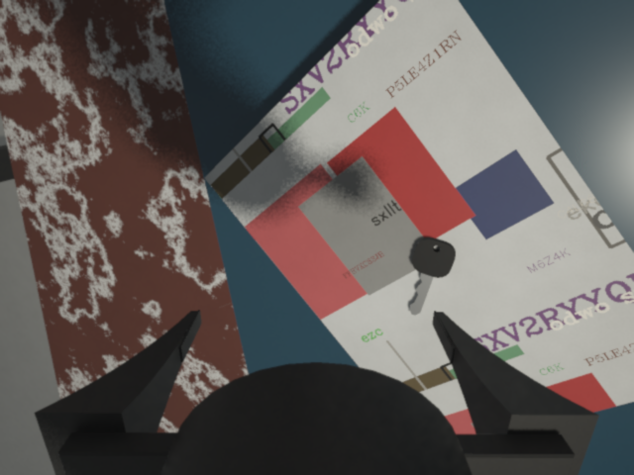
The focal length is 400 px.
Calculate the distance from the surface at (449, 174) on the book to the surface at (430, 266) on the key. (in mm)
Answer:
53
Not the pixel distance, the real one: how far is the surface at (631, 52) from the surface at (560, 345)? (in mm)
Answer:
150
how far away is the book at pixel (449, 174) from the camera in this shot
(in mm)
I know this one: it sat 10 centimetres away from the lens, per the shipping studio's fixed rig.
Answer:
100
